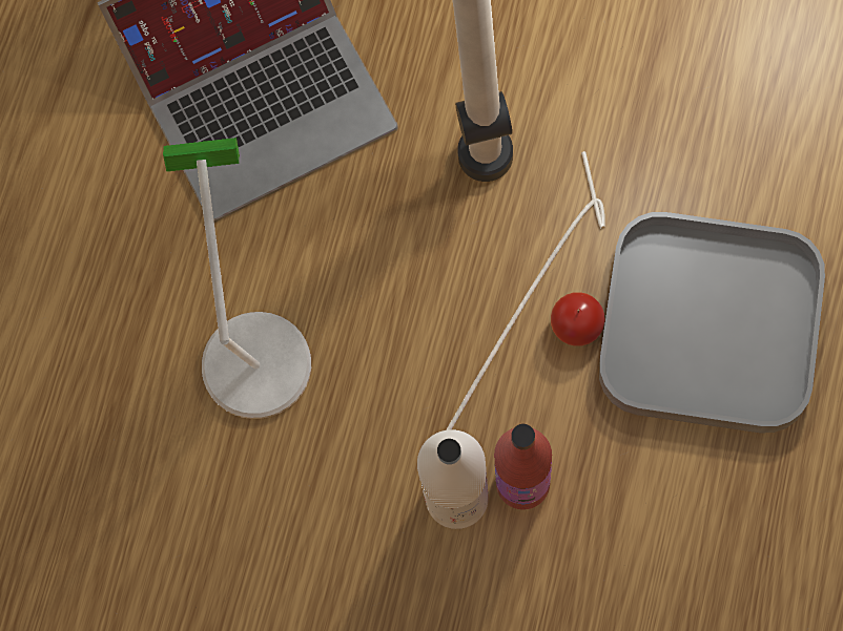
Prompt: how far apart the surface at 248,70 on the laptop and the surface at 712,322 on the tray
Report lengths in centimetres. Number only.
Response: 78

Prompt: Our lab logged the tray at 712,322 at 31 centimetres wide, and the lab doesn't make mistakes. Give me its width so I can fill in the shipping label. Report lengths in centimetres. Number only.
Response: 31

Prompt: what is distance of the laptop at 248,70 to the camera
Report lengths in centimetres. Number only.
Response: 303

